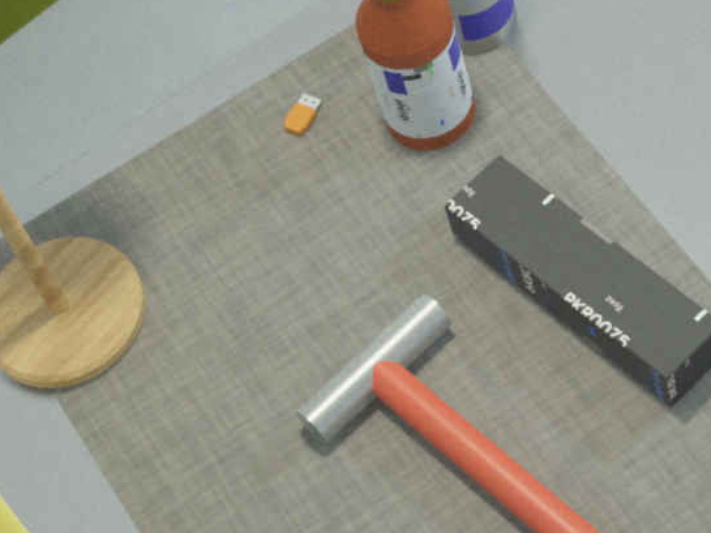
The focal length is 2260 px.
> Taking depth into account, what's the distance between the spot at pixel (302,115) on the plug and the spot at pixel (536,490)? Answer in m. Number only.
0.34
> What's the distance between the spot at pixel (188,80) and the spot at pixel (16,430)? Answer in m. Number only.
1.14
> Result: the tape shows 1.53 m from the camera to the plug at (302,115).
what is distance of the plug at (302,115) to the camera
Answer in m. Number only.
1.53
